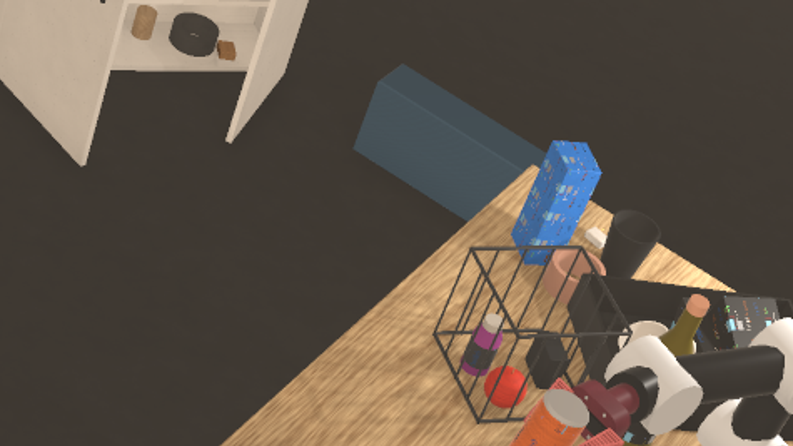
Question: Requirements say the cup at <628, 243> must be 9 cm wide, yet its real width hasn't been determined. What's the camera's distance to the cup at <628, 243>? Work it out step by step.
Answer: Actual size ≈ 7.4 cm
Edge pixels: (606, 237), (649, 252)
Size in pixels = √((649 - 606)² + (252 - 237)²) = 46 px
Focal length ≈ 2080 px
Depth = focal length · actual size / size in pixels = 2080 · 7.4 / 46 = 334.6 cm
